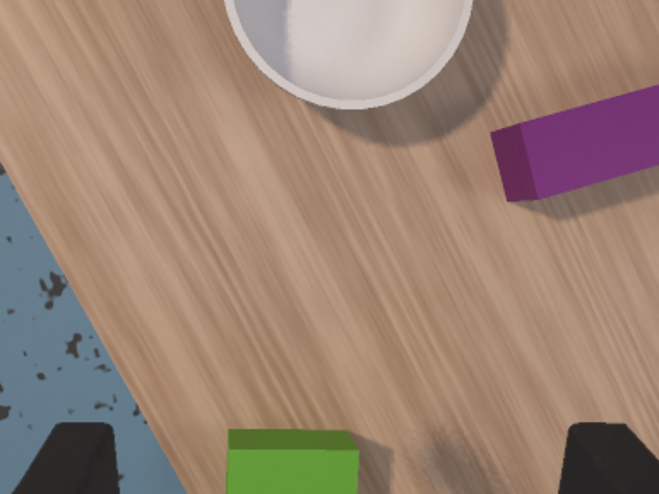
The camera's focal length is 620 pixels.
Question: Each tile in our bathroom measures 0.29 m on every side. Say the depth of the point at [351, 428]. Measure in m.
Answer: 0.254

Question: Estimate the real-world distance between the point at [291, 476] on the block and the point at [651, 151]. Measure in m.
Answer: 0.181

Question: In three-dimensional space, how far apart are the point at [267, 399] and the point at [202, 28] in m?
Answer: 0.147

